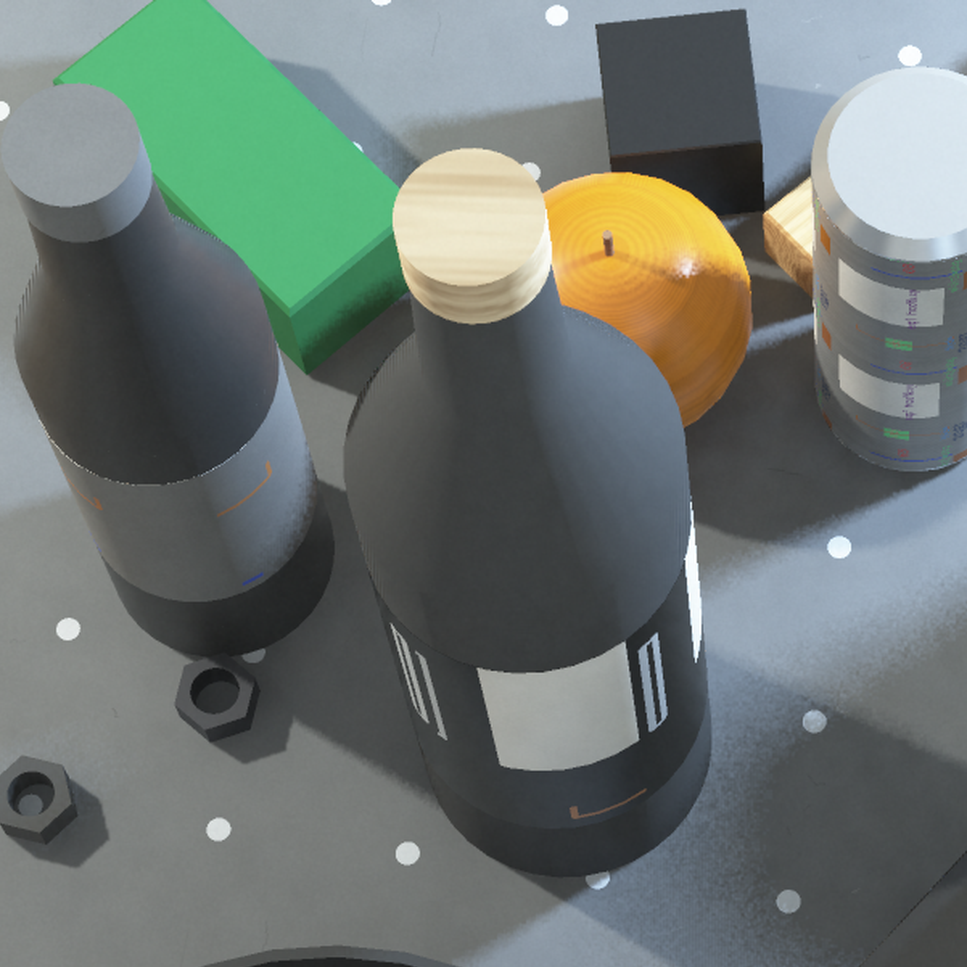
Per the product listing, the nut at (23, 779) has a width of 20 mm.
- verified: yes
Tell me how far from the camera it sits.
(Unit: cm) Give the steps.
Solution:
Real size = 2.0 cm (given)
Edges: (3, 828), (65, 771)
Apparent size = √((65 - 3)² + (828 - 771)²) = 84 px
Focal length ≈ 4110 px
Depth = focal length × real size / apparent size = 4110 × 2.0 / 84 = 97.9 cm
